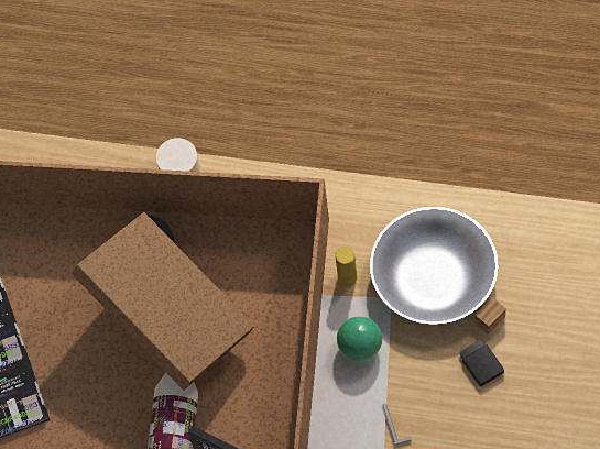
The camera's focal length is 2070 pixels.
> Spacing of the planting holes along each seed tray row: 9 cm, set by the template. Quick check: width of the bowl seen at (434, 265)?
Roughly 15 cm.
